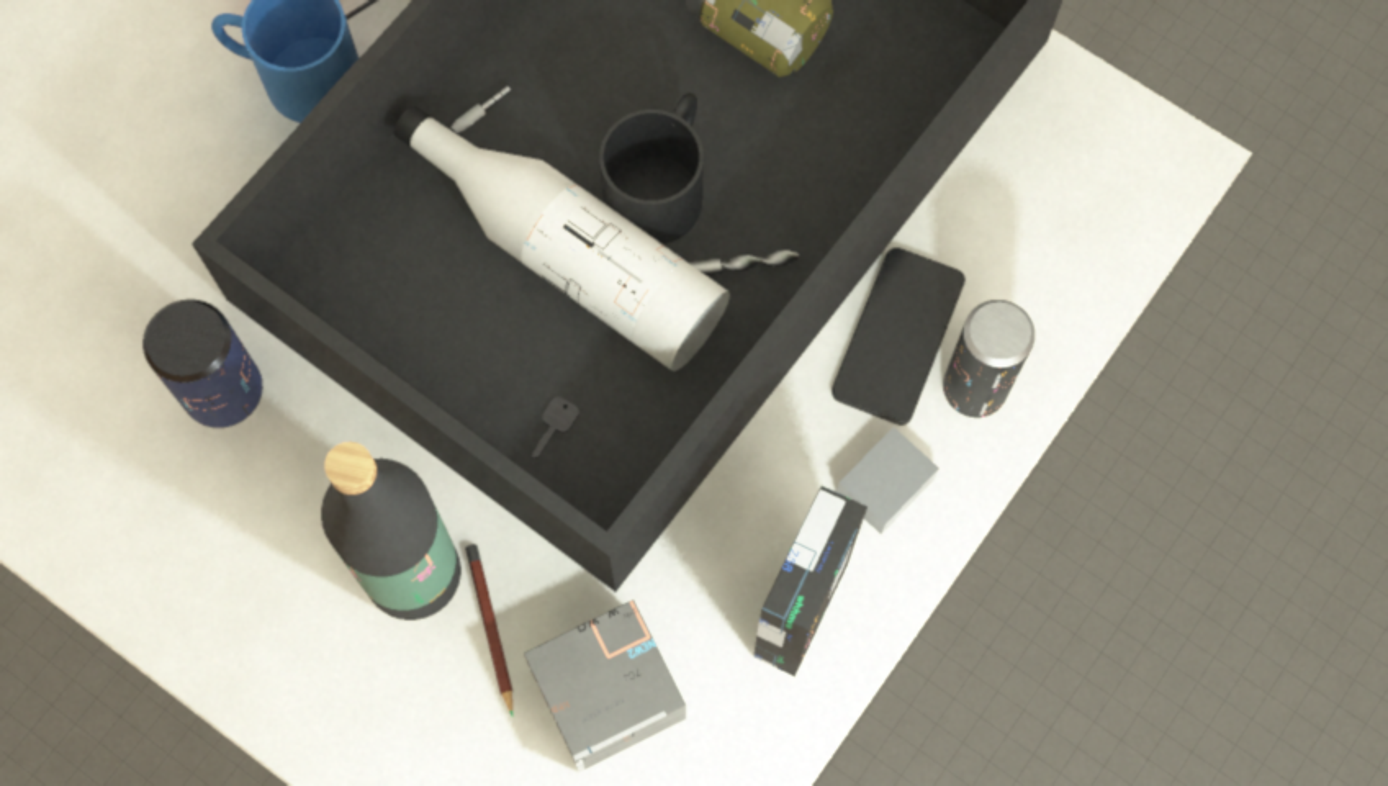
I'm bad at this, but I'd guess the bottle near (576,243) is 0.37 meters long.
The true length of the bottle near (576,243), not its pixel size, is 0.31 meters.
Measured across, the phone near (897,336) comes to 0.07 meters.
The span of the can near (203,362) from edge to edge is 0.06 meters.
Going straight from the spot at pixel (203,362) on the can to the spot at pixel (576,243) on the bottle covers 0.3 meters.
